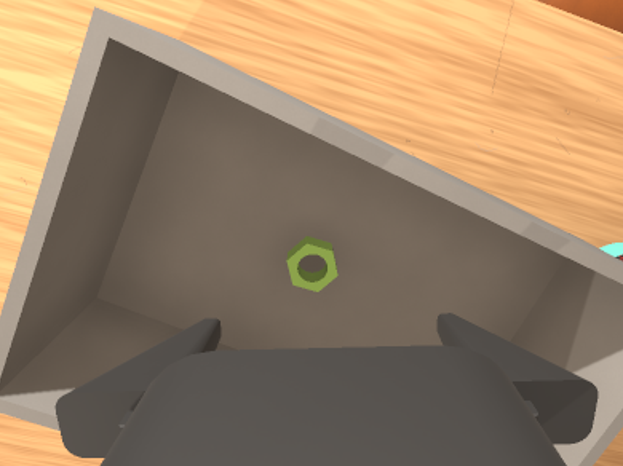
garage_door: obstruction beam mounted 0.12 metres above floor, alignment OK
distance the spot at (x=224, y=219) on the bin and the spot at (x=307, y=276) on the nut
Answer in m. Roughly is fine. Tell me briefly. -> I get 0.06 metres.
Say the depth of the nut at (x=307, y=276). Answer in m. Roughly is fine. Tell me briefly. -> Depth: 0.25 metres.
